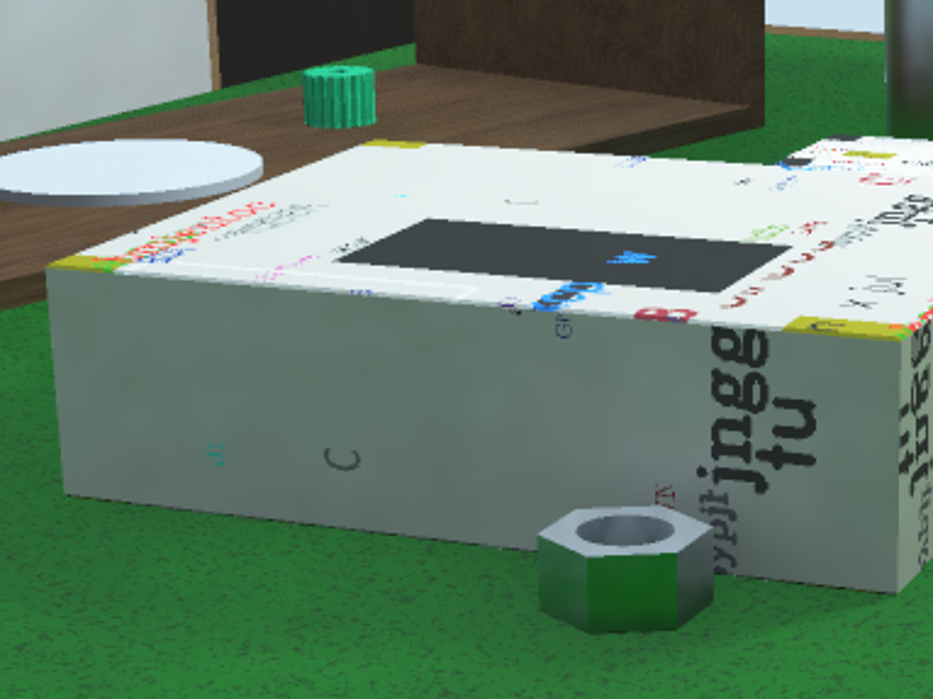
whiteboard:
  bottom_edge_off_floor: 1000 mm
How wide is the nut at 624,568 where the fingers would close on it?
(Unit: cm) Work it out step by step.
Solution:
Distance from the camera ≈ 60.7 cm
Endpoints: (539, 569), (712, 569)
Span in pixels = 712 − 539 = 173 px
Focal length ≈ 2910 px
True span = distance from the camera × span in pixels ÷ focal length = 60.7 × 173 ÷ 2910 = 3.6 cm
